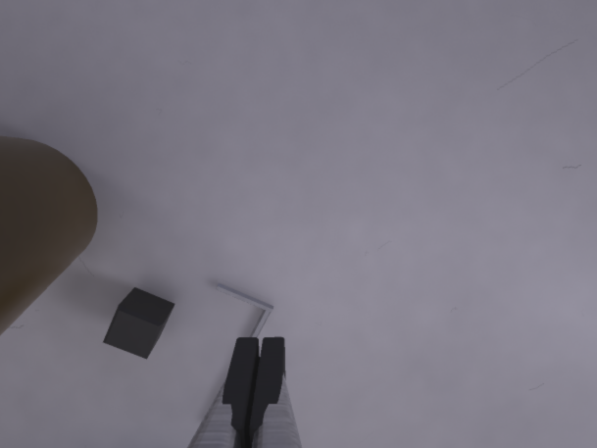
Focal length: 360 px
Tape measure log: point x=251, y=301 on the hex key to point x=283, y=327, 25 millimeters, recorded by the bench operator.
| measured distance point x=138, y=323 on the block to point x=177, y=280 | 28 millimeters |
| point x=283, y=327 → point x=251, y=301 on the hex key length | 25 millimeters |
